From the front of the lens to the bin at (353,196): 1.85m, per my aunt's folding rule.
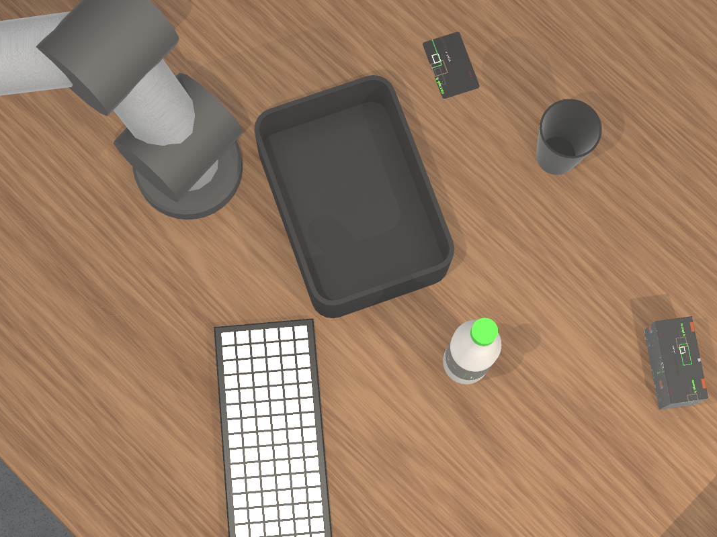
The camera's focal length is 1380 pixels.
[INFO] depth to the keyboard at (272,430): 1.77m
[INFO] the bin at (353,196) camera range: 1.85m
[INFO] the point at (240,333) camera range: 1.79m
